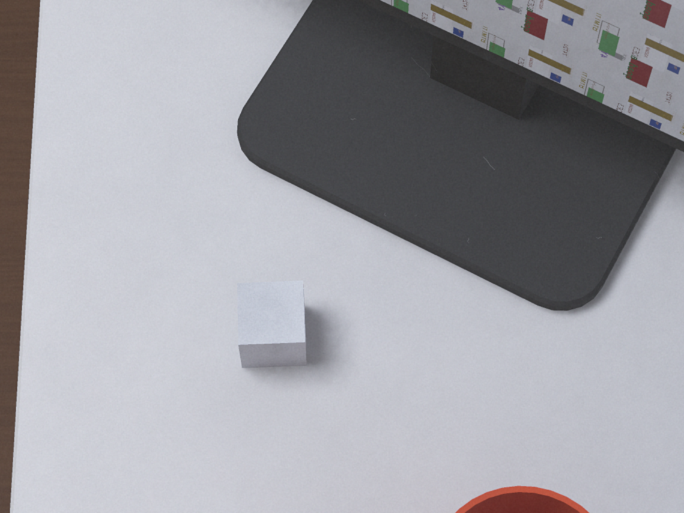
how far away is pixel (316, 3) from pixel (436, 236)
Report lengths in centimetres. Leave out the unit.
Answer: 15.9
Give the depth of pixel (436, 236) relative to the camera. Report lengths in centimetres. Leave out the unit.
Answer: 95.7
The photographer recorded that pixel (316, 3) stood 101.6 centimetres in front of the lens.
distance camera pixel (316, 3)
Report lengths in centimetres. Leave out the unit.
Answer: 101.6
